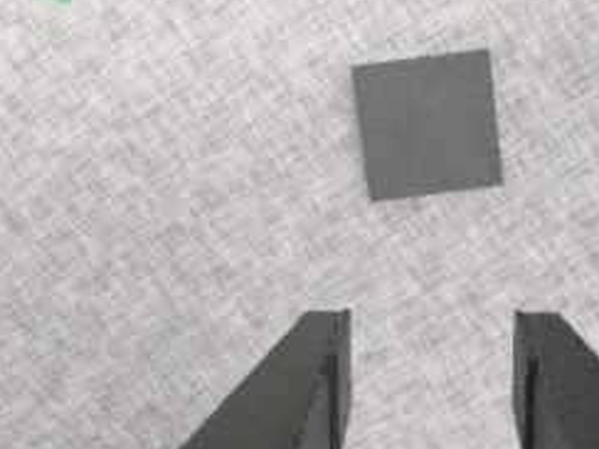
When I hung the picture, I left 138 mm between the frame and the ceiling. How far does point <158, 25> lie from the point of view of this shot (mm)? Maybe 416 mm.
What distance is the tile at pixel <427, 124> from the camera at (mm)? I'd say 406 mm.
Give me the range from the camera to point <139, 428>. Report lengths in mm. I'd say 469 mm.
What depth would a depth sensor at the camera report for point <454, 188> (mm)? Estimated at 412 mm.
